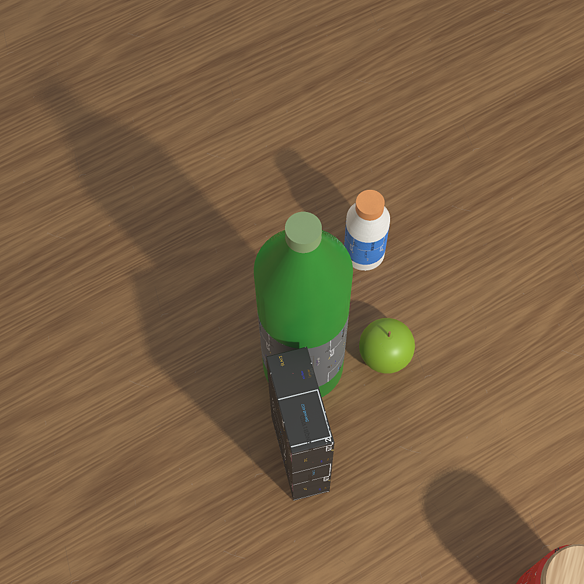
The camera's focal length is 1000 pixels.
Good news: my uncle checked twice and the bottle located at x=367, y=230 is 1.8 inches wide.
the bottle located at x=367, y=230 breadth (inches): 1.8
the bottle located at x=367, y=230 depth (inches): 42.5
